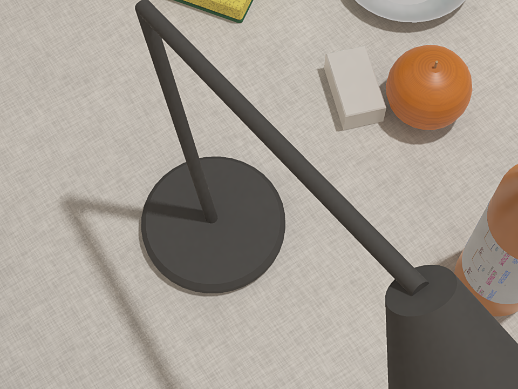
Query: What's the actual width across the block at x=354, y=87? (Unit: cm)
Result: Width-wise, the block at x=354, y=87 comes in at 4.7cm.
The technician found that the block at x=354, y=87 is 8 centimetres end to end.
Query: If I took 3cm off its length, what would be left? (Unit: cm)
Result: It works out to 5cm.
